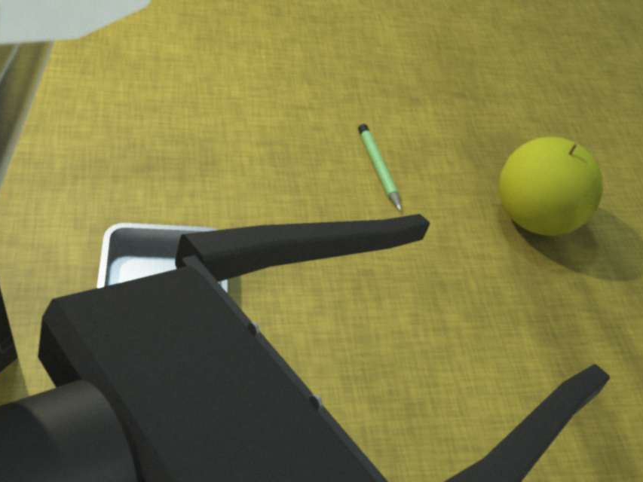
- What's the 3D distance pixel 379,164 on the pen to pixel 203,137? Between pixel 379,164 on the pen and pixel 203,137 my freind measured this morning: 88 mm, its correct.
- 88 mm.
